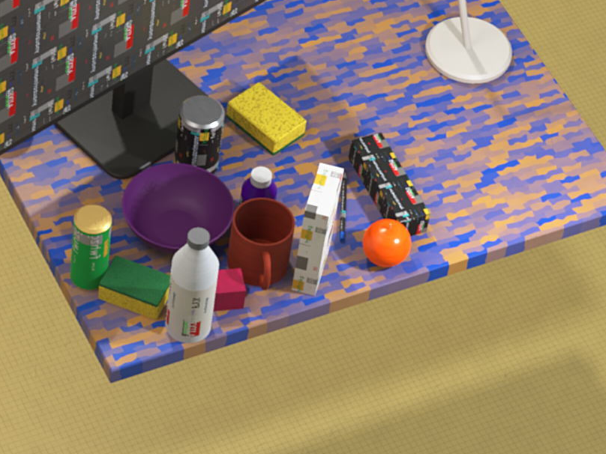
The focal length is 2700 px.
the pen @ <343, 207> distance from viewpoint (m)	4
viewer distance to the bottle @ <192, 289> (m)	3.7
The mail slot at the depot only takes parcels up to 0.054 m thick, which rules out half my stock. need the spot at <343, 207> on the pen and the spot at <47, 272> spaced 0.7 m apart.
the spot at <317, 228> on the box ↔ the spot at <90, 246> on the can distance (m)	0.3
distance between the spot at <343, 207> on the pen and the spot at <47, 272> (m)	1
